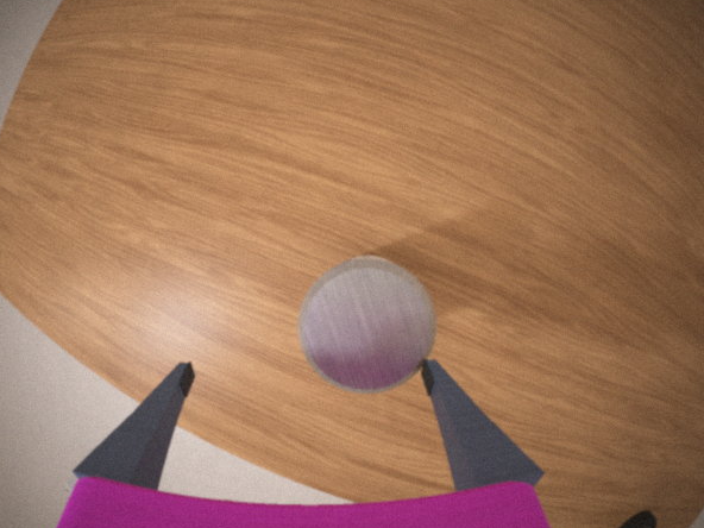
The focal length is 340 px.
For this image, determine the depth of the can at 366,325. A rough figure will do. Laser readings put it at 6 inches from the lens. 6 inches
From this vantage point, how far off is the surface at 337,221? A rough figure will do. 11 inches
